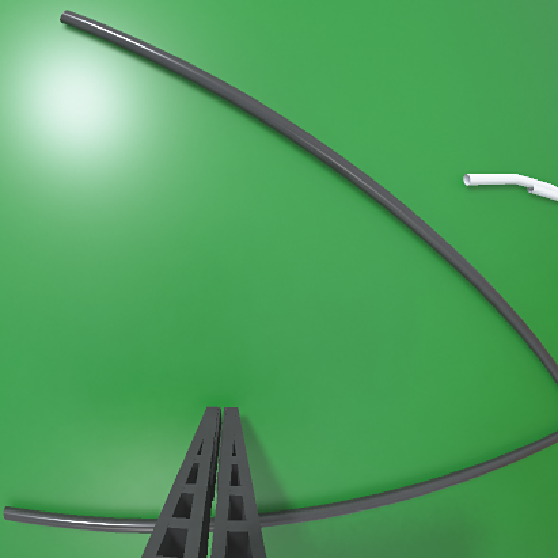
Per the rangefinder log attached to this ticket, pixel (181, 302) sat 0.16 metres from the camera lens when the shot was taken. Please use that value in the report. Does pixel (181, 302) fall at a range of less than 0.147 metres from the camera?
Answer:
Nope
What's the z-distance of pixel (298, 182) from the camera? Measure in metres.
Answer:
0.171 metres
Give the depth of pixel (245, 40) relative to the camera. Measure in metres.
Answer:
0.167 metres
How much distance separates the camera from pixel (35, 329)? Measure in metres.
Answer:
0.146 metres
